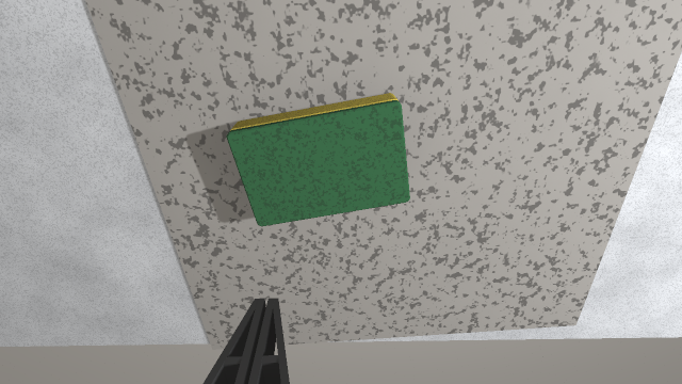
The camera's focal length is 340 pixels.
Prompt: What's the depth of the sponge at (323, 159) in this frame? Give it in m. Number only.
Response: 0.223

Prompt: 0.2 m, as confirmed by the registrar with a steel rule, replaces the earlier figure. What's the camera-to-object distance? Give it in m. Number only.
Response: 0.2

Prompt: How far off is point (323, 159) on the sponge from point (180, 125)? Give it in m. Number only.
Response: 0.093

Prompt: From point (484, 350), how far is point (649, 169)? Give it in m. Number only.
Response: 1.594

